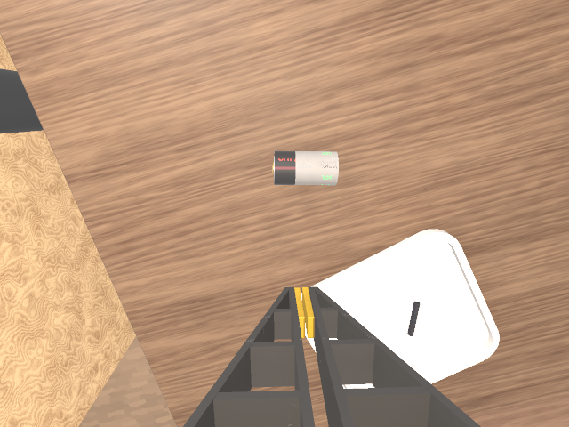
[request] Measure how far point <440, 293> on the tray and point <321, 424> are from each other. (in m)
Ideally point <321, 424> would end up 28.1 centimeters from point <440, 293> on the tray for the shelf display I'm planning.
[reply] 0.229 meters
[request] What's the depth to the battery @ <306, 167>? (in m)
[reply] 0.334 meters
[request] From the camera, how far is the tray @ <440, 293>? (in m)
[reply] 0.406 meters
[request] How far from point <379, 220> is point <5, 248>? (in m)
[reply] 0.61 meters
